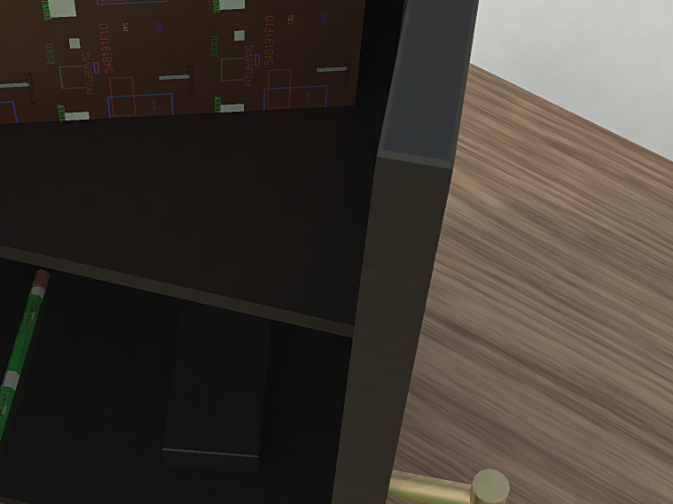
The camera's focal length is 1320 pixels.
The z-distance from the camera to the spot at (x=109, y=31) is 51.5 cm.
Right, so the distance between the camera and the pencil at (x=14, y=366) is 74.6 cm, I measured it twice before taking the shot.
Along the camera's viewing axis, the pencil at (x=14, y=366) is 74.6 cm out.
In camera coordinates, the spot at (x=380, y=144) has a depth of 24.1 cm.
